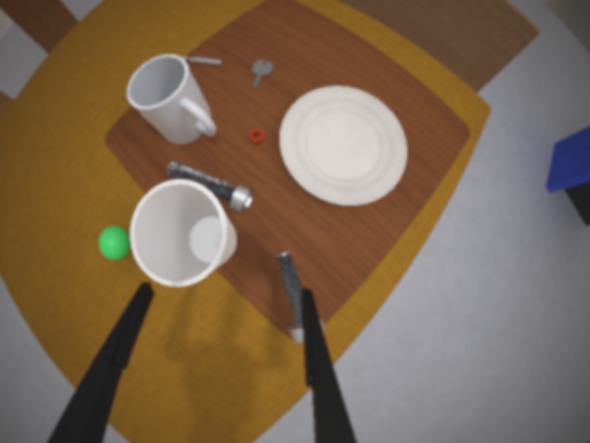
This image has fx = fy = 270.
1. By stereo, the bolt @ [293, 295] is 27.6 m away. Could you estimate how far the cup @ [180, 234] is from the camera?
~27.9cm
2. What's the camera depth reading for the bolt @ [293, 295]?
I think there's been a mix-up: it looks like 27.6cm, not 27.6 m.
